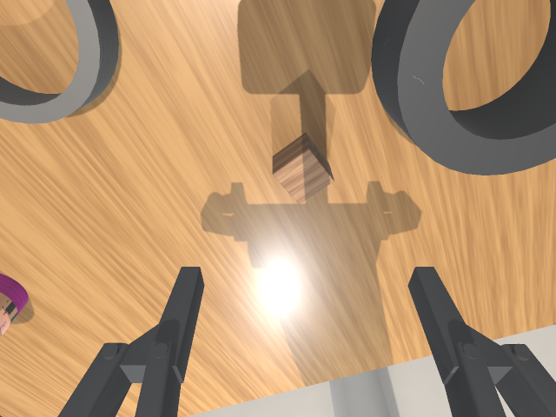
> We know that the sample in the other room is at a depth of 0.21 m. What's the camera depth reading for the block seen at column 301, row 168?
0.197 m
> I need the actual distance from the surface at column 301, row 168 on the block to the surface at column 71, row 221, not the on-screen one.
0.178 m
